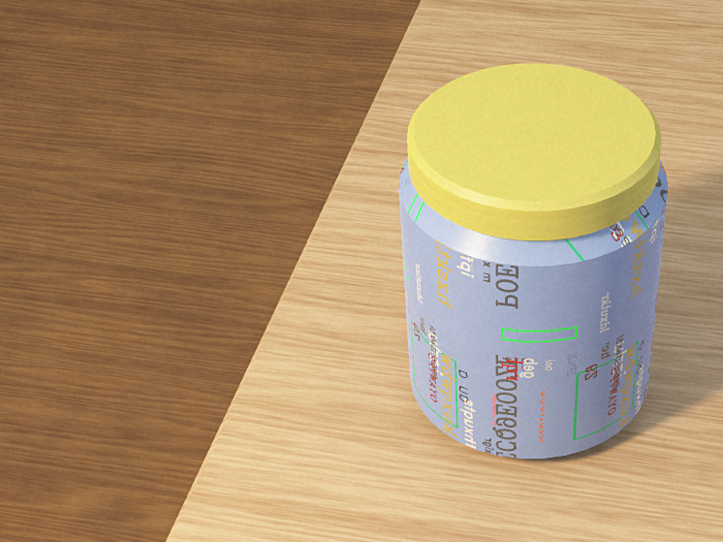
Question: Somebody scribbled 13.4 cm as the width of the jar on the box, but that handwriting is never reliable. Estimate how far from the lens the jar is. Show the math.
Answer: Actual size ~ 8.2 cm
Opposite edges: (403, 260), (660, 260)
Size in pixels = 660 - 403 = 257 px
Focal length ~ 1440 px
Distance = focal length * actual size / size in pixels = 1440 * 8.2 / 257 = 45.9 cm
